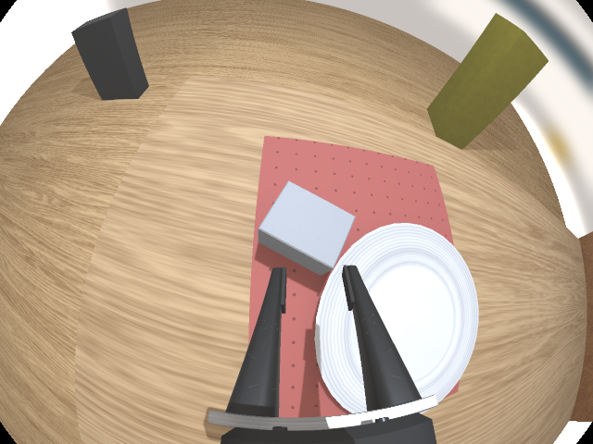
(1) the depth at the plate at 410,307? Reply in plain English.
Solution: The camera is 9.2 in from the plate at 410,307.
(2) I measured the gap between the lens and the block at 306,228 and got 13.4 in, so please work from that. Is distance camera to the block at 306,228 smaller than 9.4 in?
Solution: No
